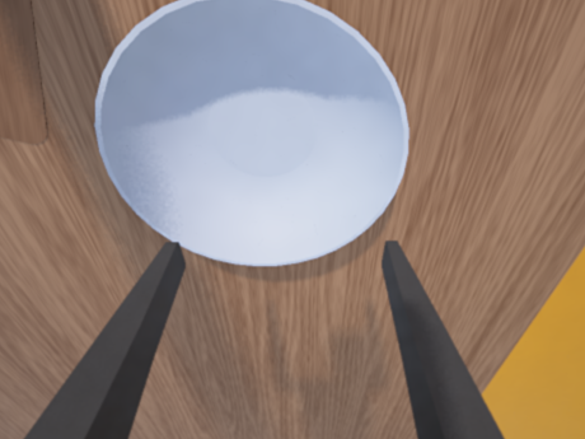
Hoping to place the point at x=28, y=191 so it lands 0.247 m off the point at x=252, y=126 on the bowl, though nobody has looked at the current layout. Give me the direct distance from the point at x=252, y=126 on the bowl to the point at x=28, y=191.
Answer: Straight line: 0.193 m.
